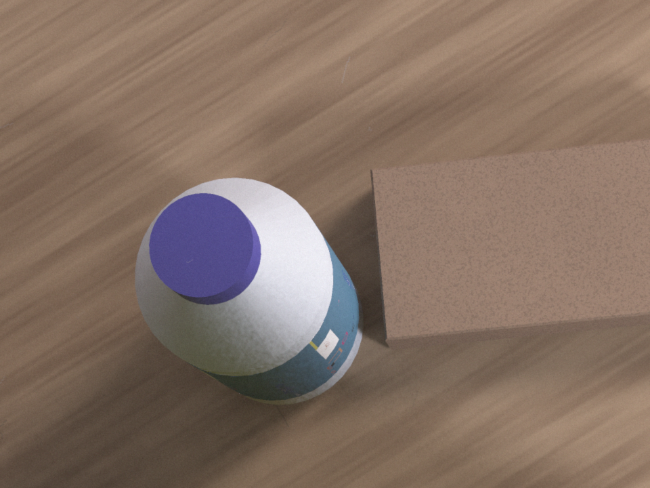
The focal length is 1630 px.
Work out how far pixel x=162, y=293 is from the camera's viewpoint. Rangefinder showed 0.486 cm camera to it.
I think there's been a mix-up: it looks like 0.486 meters, not 0.486 cm.
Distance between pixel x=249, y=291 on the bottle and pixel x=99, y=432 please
0.149 meters
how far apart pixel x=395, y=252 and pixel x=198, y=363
0.104 meters
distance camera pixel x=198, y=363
0.497 meters
